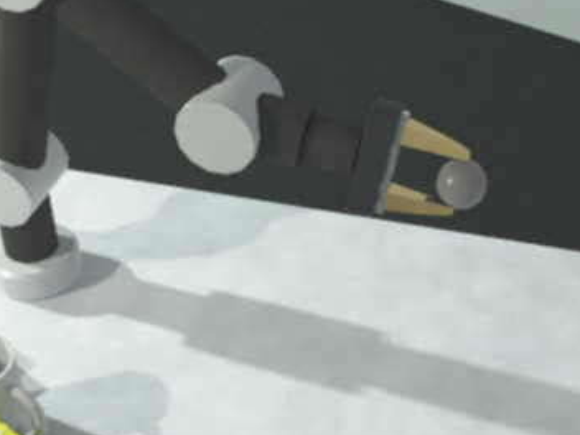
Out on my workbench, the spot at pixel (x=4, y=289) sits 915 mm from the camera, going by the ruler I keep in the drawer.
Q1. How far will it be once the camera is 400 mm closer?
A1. 515 mm

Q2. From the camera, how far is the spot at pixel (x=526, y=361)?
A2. approximately 858 mm

